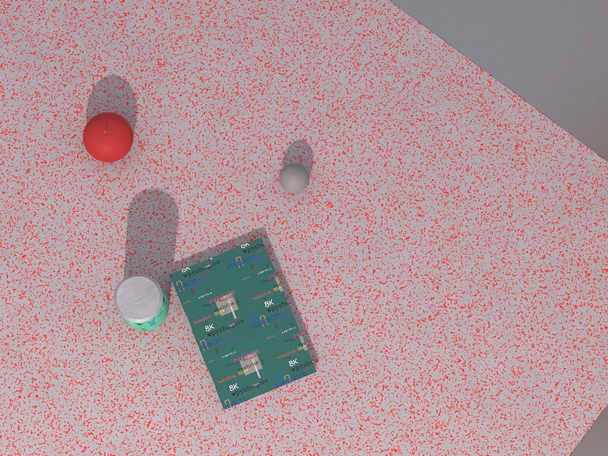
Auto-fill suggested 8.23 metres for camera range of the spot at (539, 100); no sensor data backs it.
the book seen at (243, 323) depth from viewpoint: 2.76 metres.
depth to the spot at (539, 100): 3.78 metres.
